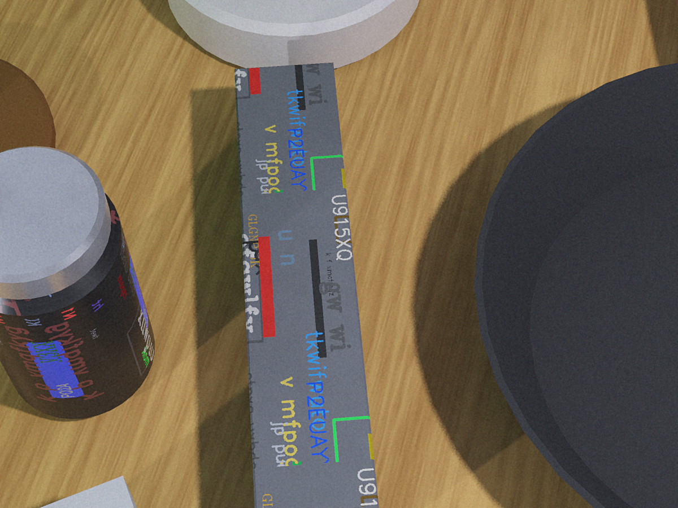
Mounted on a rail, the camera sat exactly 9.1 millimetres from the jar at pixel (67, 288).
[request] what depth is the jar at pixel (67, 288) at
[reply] It looks closer to 406 millimetres, so I'd double-check that 9.1 millimetres.
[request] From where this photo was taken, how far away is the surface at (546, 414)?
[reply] 472 millimetres
